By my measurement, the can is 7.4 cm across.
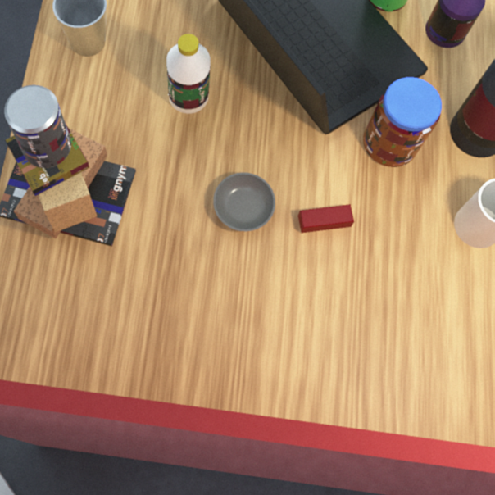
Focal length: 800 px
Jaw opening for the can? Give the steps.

Real span ≈ 7.4 cm (as stated)
Answer: 7.4 cm
